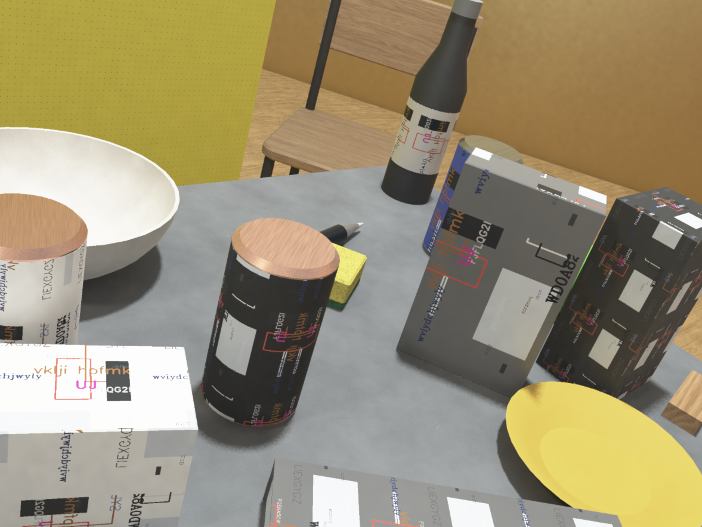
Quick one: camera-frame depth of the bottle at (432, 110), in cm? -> 78.6 cm
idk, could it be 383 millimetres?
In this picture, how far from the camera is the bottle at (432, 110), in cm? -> 78.6 cm
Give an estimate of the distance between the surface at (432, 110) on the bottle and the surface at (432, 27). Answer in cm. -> 128.6 cm
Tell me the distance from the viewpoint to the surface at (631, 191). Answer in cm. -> 385.1 cm
